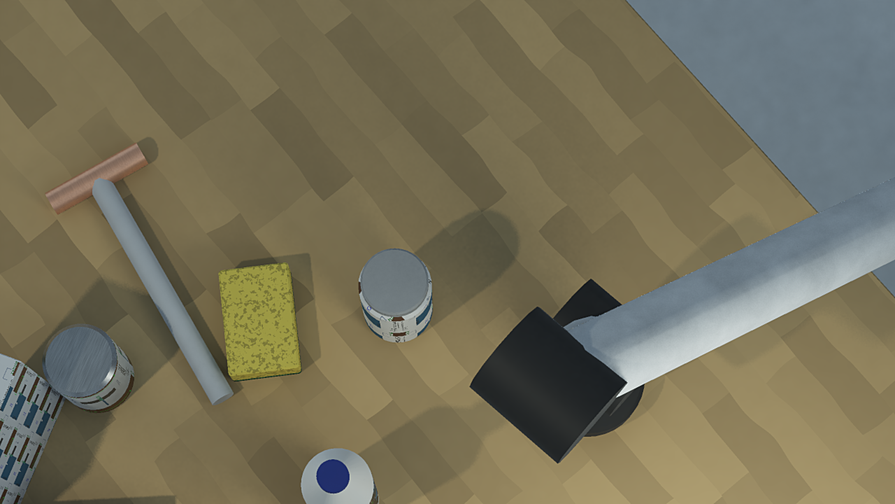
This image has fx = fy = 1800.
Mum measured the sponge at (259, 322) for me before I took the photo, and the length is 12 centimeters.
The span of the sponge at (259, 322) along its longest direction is 12 centimeters.
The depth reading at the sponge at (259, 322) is 193 centimeters.
